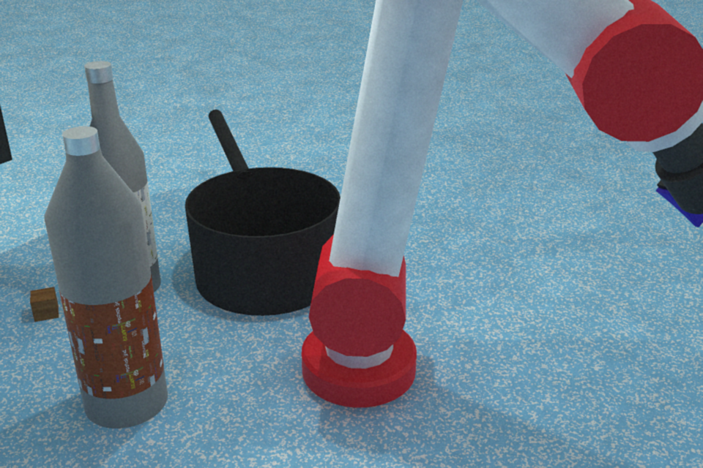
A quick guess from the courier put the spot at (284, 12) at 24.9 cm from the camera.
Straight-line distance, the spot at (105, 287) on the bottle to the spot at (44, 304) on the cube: 28.4 cm.
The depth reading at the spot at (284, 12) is 233.5 cm.
